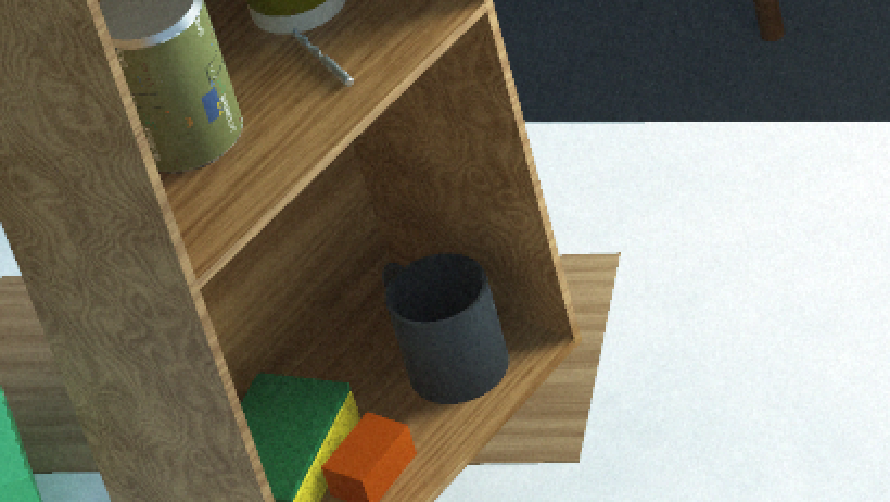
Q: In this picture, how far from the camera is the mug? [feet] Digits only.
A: 7.3
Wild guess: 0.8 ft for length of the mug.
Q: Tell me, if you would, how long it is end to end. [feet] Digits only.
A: 0.4
